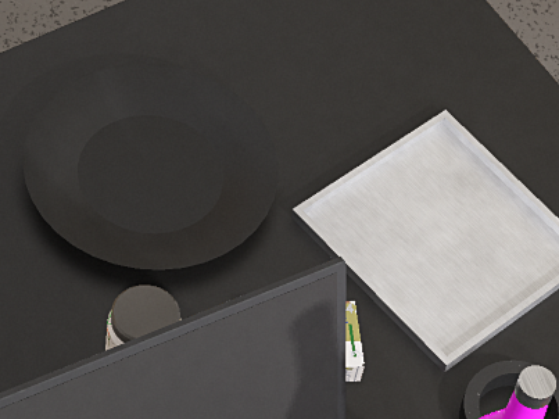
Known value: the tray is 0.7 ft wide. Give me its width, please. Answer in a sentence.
In reality, the tray is 0.7 ft wide.
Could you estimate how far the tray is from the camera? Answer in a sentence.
The depth of the tray is 6.5 ft.
